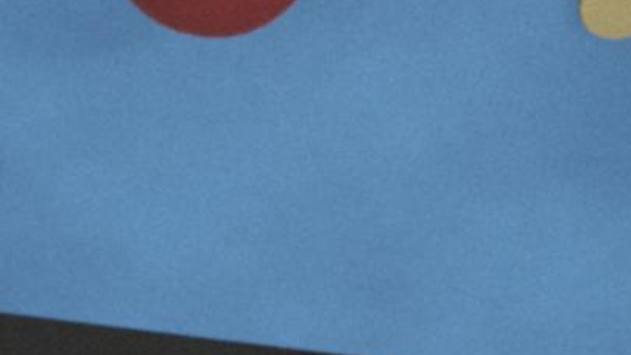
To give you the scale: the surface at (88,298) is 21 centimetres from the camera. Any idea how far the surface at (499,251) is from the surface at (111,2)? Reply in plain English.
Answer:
A string stretched from the surface at (499,251) to the surface at (111,2) would measure 13.3 centimetres.
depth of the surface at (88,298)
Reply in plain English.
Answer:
The distance between the lens and the surface at (88,298) is 21 centimetres.
